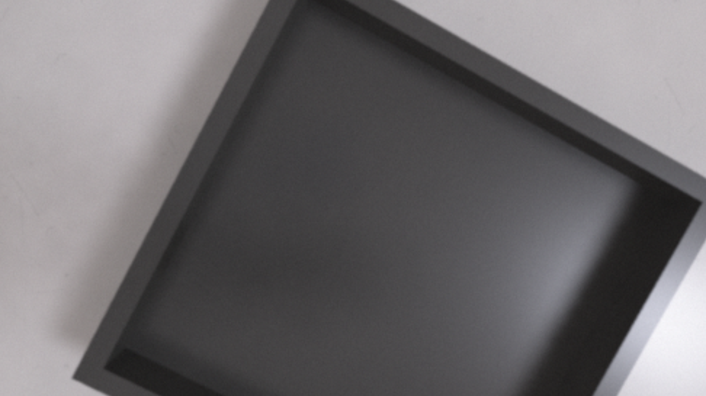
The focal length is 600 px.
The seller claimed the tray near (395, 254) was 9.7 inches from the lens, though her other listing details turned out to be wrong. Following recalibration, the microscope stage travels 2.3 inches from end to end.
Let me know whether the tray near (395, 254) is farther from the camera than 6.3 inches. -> Yes.
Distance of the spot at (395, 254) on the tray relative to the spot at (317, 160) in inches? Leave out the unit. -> 1.7
